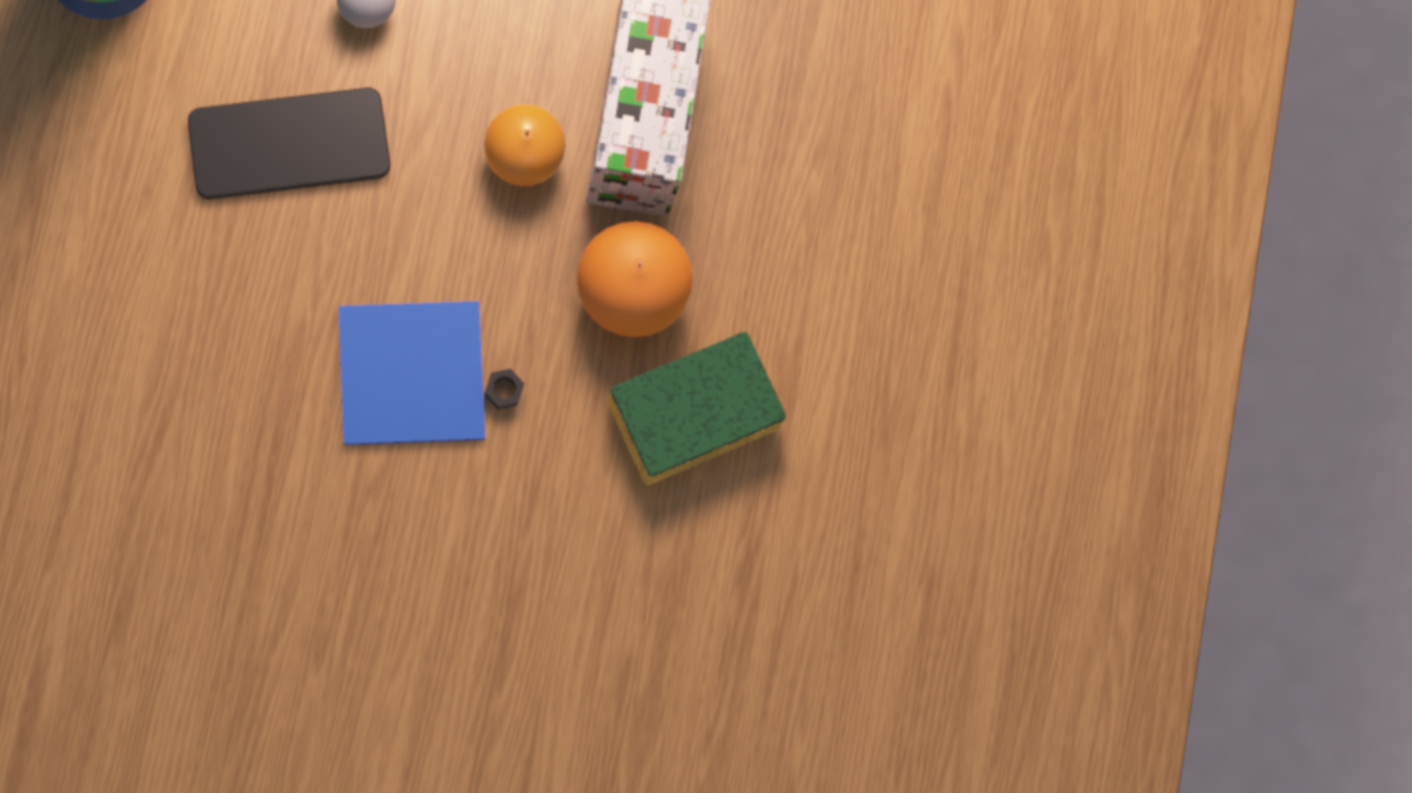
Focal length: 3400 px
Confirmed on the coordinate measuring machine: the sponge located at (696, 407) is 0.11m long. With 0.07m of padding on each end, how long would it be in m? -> 0.25
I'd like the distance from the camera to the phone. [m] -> 2.43
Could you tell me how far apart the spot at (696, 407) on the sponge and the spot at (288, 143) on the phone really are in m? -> 0.35
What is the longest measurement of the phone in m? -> 0.14
